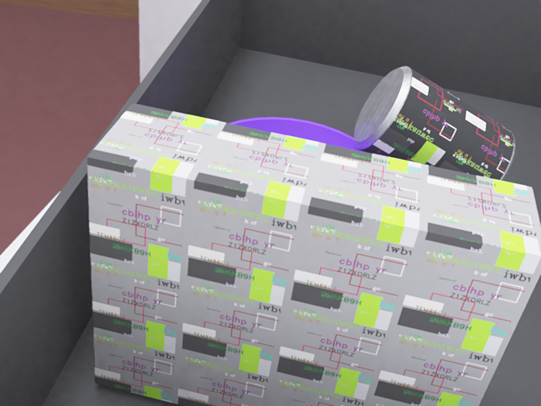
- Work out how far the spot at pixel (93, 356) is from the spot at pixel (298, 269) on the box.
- 17.8cm
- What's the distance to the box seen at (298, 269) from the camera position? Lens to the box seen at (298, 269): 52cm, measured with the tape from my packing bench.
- 52cm
